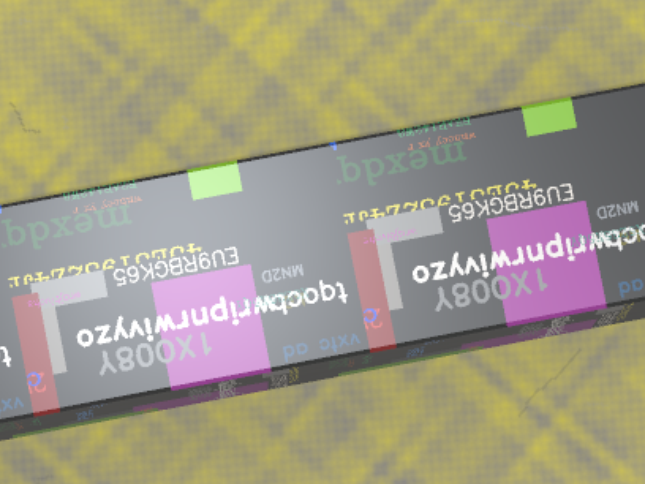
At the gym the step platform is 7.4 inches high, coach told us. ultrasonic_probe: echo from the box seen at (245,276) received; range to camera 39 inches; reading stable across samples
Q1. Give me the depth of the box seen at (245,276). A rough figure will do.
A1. The stated value is 39 inches.

